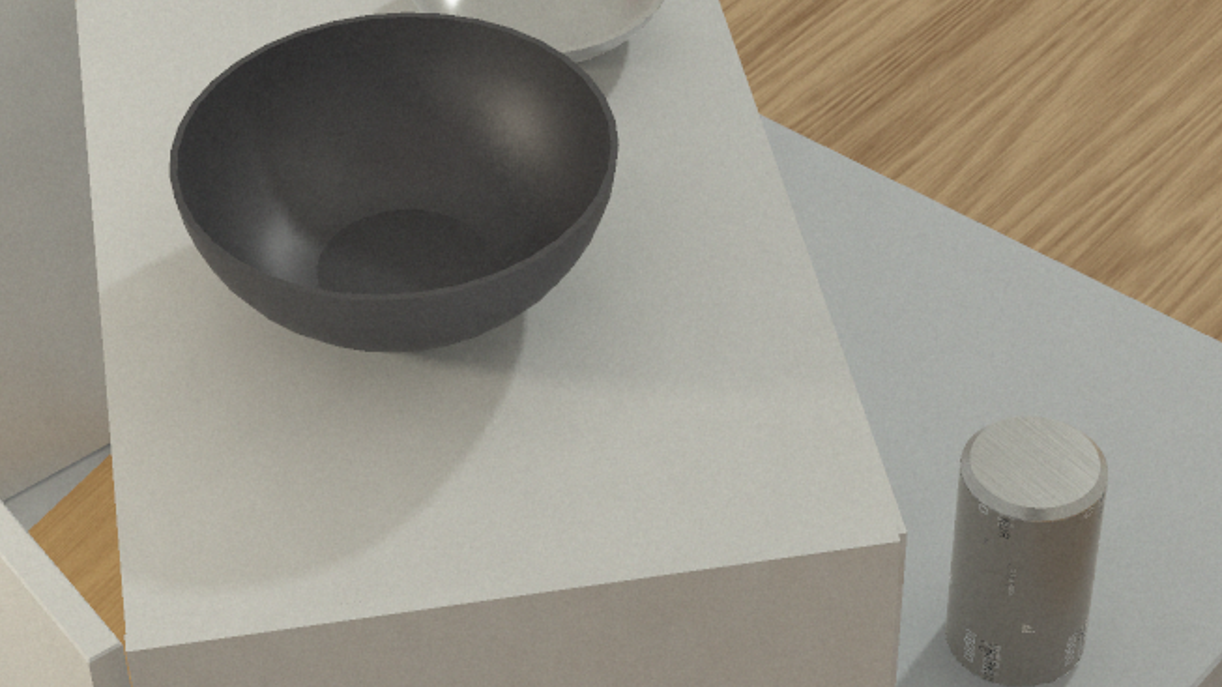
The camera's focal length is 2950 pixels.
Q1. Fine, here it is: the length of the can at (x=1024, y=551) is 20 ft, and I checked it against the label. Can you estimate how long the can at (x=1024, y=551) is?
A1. Roughly 0.4 ft. The 20 ft figure must have the wrong number or unit.

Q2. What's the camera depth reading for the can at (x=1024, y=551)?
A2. Approx. 4.3 ft.

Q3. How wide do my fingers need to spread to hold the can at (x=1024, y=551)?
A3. Approx. 0.2 ft.

